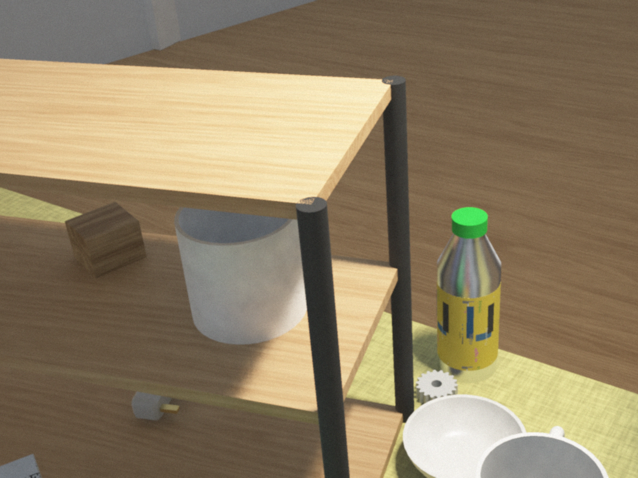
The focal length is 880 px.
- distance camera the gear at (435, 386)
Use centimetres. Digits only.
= 79
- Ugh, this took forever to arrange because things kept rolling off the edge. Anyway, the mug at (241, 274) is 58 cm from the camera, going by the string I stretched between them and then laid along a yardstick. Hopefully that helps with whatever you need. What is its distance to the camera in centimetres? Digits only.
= 58
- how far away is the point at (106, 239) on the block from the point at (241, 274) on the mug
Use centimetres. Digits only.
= 16
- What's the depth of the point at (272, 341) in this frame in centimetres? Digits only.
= 61
